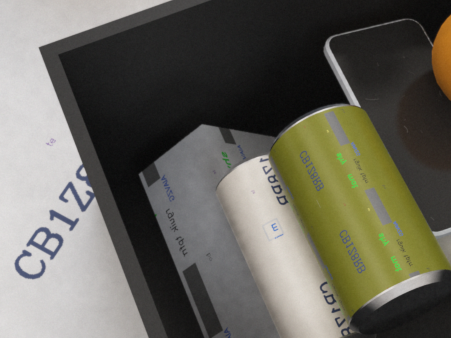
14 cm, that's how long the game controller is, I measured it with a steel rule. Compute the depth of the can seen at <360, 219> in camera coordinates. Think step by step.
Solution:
Physical size ≈ 13.3 cm
Opposite edges: (308, 112), (412, 320)
Size in the image = √((412 - 308)² + (320 - 112)²) = 233 px
Focal length ≈ 1000 px
Depth = focal length × physical size / size in the image = 1000 × 13.3 / 233 = 57.1 cm
